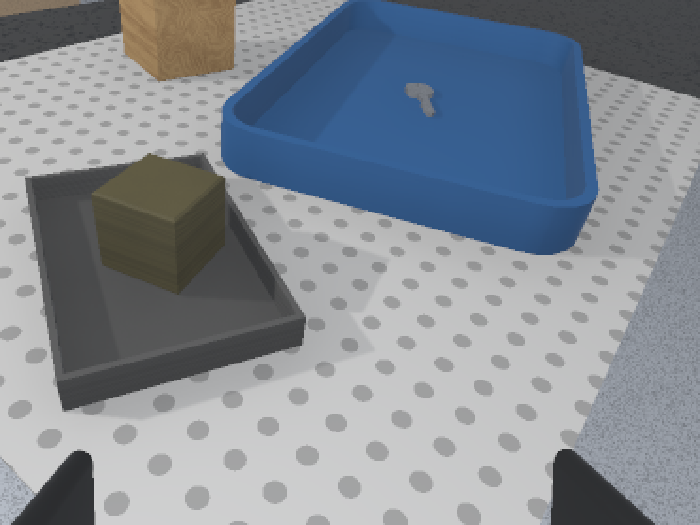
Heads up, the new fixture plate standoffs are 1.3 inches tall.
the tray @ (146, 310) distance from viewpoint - 8.8 inches
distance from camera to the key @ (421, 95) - 16.6 inches
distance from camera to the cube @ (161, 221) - 8.3 inches
